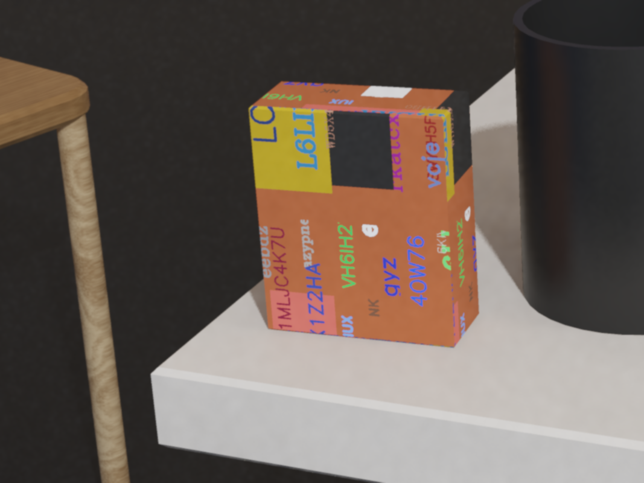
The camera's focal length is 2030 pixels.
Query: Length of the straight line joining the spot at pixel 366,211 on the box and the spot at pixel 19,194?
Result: 232.2 centimetres
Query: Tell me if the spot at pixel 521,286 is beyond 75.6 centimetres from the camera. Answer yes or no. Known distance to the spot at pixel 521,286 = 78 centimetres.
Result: Yes
